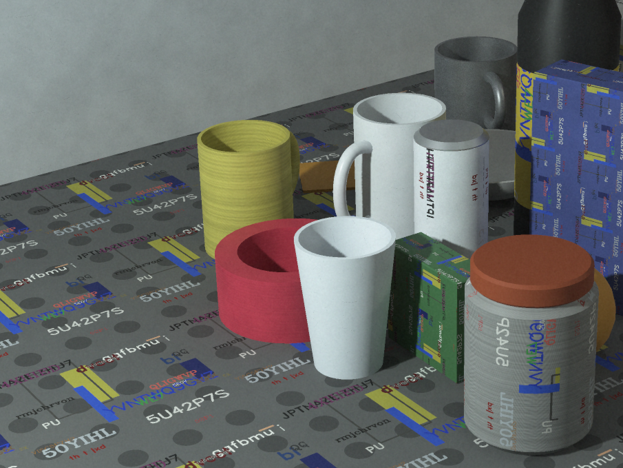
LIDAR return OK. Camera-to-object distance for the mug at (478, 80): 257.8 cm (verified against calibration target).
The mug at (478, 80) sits 257.8 cm from the camera.
